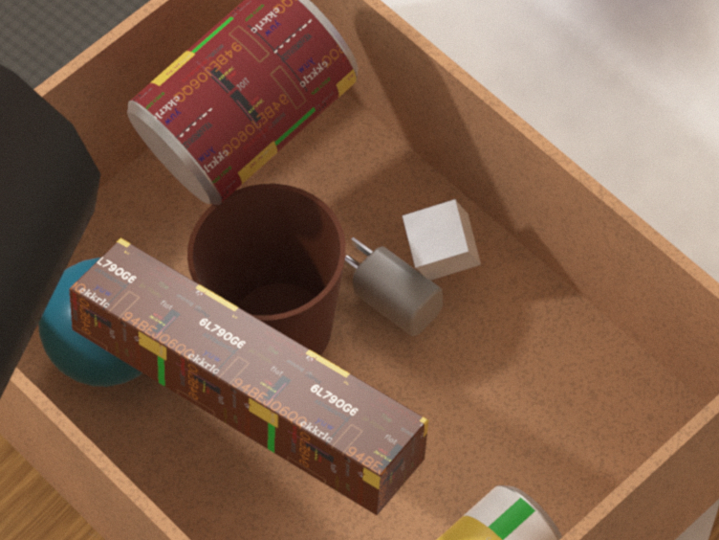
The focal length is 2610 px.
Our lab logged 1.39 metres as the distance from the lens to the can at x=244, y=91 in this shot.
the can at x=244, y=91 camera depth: 1.39 metres
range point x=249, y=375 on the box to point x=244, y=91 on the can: 0.15 metres
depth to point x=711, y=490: 1.4 metres
